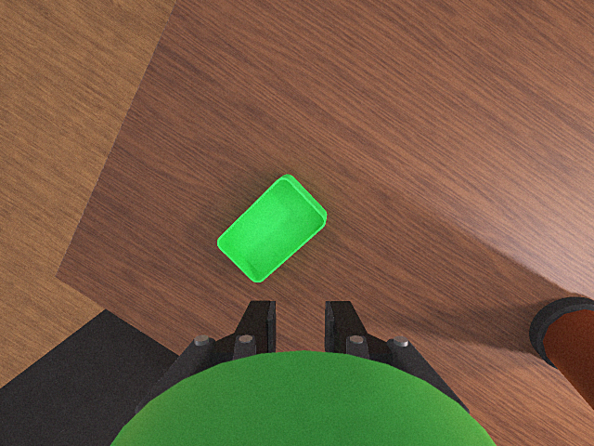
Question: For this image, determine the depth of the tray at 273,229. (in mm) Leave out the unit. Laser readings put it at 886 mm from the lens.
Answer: 886

